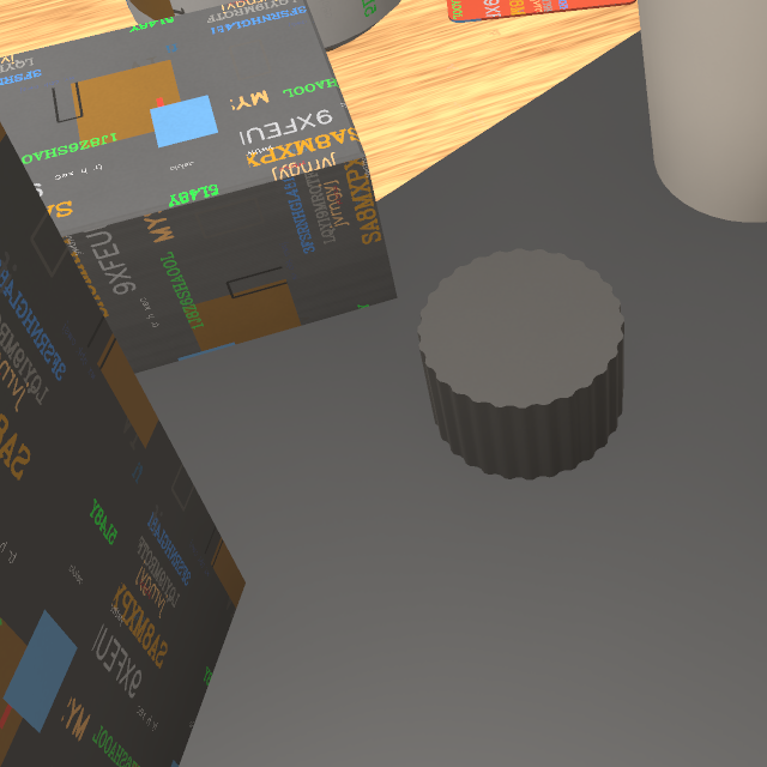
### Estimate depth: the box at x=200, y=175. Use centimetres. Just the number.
23.1

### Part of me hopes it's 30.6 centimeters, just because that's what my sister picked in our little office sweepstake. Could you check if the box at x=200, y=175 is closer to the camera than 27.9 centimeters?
Yes

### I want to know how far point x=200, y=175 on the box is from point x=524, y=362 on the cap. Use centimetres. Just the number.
7.3

